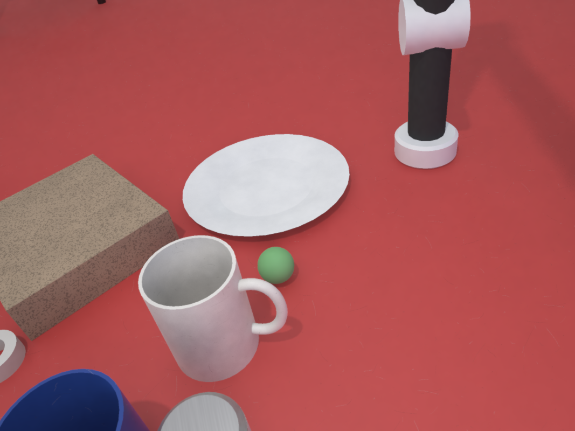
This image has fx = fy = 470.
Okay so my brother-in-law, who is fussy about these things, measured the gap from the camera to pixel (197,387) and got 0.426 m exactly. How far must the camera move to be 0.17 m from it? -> 0.256 m.
